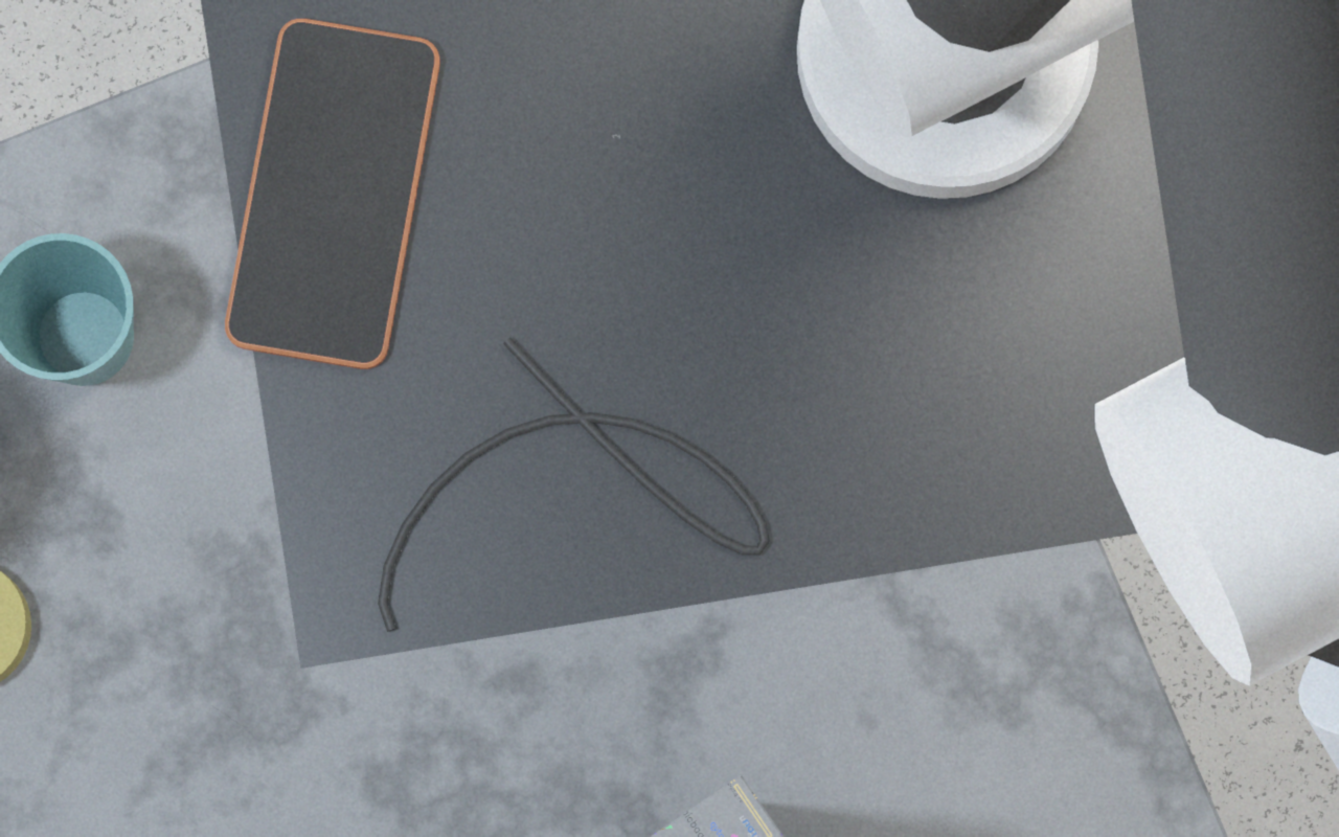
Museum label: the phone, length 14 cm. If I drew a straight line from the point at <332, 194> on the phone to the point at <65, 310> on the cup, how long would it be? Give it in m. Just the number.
0.12
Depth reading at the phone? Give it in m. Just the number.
1.73
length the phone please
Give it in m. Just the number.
0.14
